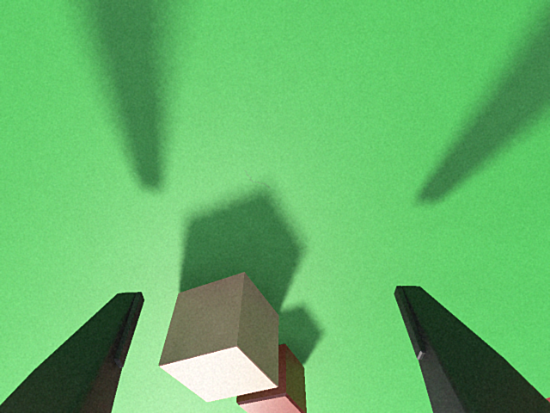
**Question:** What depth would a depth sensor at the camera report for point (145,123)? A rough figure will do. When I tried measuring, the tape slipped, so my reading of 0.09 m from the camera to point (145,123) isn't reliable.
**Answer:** Approx. 0.1 m.

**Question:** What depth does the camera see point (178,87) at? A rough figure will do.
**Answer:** Approx. 0.1 m.

